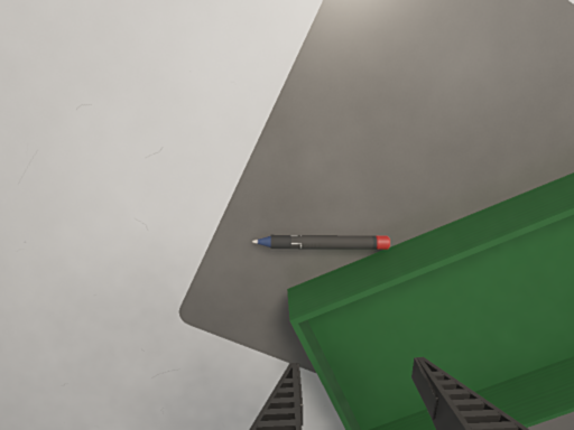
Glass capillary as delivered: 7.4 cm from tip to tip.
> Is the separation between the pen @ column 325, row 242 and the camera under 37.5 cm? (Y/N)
Y
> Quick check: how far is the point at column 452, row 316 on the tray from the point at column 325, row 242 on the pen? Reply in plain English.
Taking depth into account, the point at column 452, row 316 on the tray and the point at column 325, row 242 on the pen are 13.2 cm apart.
